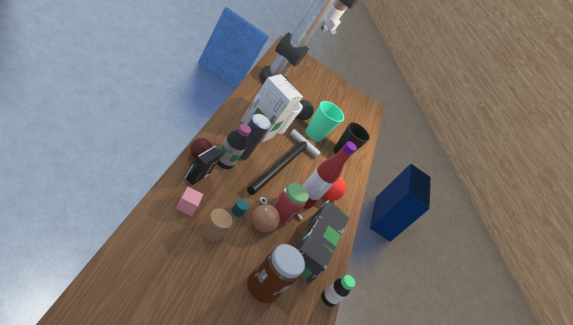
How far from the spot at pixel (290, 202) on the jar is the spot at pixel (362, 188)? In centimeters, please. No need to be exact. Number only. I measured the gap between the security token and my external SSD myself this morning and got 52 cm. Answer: 41
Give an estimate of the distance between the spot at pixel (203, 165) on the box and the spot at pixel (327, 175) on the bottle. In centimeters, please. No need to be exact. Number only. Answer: 32
